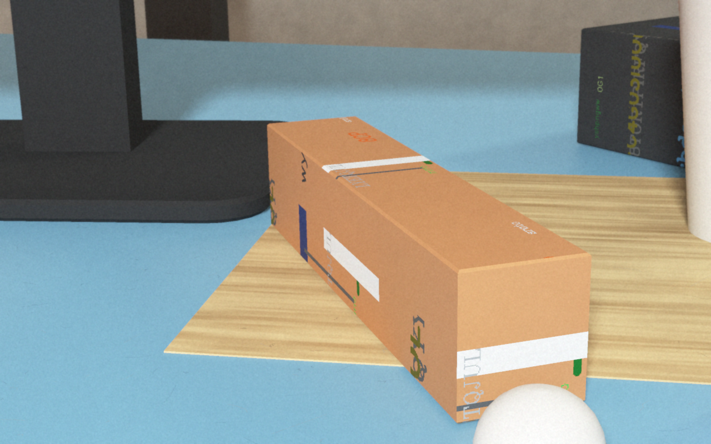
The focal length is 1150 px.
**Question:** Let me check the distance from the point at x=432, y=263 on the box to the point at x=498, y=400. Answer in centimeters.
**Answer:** Approx. 6 cm

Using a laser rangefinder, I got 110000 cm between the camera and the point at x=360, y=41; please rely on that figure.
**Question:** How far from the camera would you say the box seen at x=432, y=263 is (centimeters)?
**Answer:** Approx. 31.5 cm

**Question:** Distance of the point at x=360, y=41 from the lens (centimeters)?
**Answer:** About 354.9 cm, going by the photo. Is 110000 cm a typo?

